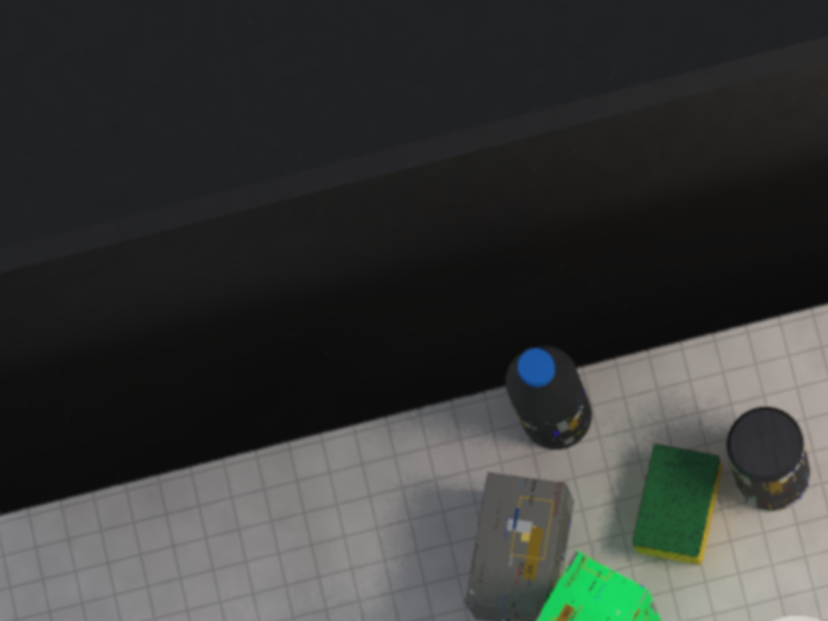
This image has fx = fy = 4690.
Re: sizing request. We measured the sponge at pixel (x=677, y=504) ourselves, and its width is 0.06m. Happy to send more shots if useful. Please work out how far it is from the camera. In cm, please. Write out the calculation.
Physical size ≈ 6.0 cm, as given
Edge pixels: (643, 496), (712, 511)
Apparent size = sqrt((712 - 643)^2 + (511 - 496)^2) = 71 px
Distance = focal length * physical size / apparent size = 4690 * 6.0 / 71 = 396.3 cm
